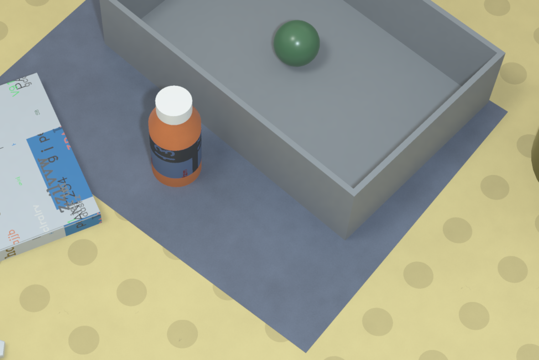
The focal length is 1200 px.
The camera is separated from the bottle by 990 mm.
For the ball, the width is 42 mm.
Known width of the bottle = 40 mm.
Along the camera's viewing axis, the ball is 1008 mm out.
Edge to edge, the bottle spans 40 mm.
